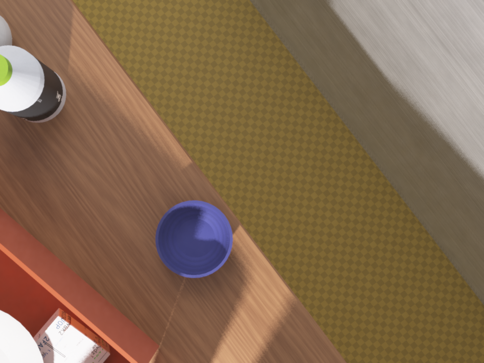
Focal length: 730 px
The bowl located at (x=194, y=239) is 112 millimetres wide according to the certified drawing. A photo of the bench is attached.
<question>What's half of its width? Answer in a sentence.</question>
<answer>It works out to 56 millimetres.</answer>
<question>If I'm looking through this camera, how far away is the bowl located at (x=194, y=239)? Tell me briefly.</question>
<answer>1105 millimetres.</answer>
